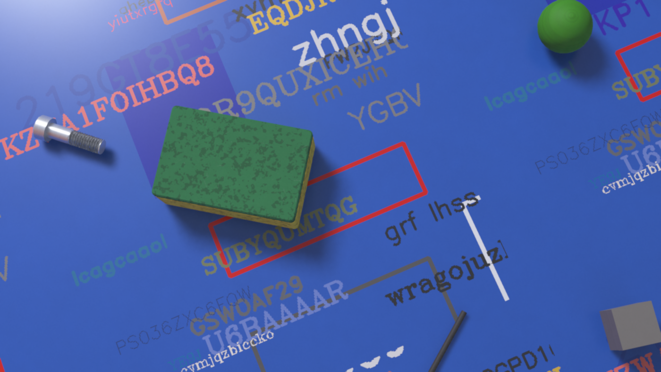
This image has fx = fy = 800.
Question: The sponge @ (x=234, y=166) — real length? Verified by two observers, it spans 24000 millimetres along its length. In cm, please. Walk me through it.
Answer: 24000 millimetres can't be right, so I'll go by the picture.
Depth ≈ 57.0 cm
Edge pixels: (161, 152), (307, 180)
Size in pixels = √((307 − 161)² + (180 − 152)²) = 149 px
True size = depth × size in pixels ÷ focal length = 57.0 × 149 ÷ 800 = 10.6 cm
